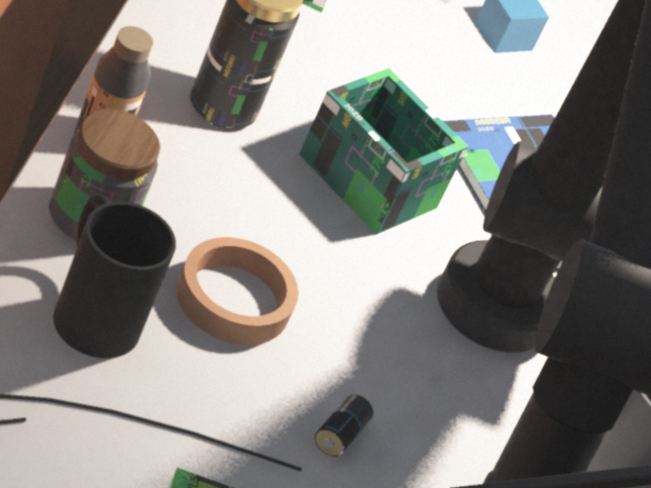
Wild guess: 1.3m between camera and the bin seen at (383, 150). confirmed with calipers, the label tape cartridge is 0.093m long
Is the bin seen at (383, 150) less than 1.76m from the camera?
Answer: Nope
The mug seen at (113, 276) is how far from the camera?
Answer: 1.87m
